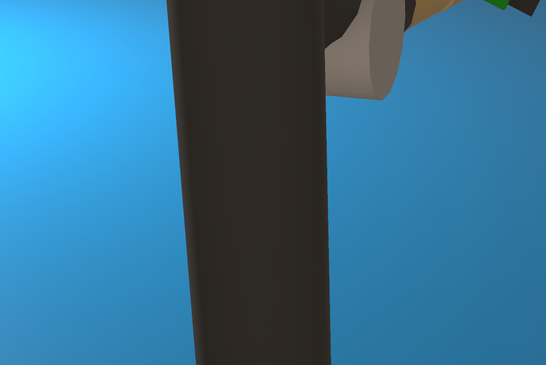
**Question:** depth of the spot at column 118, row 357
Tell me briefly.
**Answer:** Maybe 83 centimeters.

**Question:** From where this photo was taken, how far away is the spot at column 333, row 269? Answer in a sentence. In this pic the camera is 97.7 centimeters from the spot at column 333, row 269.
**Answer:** It's 97.7 centimeters.

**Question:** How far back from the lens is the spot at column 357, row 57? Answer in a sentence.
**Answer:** The depth is 53.6 centimeters.

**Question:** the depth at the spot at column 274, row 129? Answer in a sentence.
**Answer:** The depth is 37.1 centimeters.

